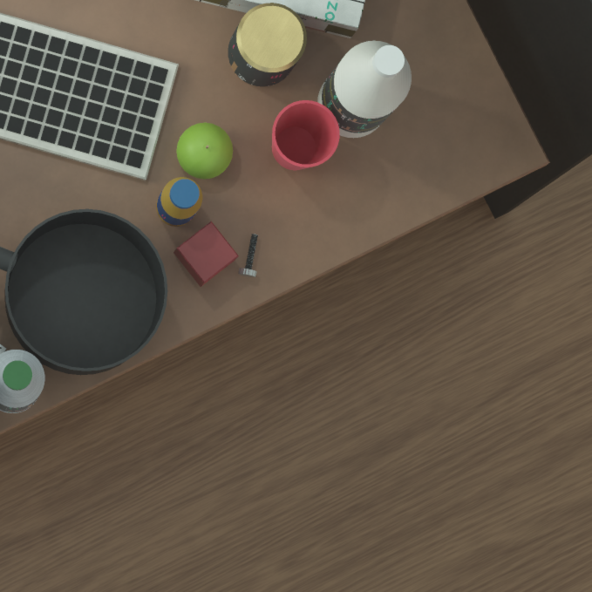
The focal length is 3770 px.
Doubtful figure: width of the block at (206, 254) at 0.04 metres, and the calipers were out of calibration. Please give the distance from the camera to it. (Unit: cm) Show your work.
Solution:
Real span ≈ 5.1 cm
Endpoints: (187, 268), (224, 239)
Apparent span = √((224 − 187)² + (268 − 239)²) = 47 px
Distance = focal length × real span / apparent span = 3770 × 5.1 / 47 = 409.1 cm
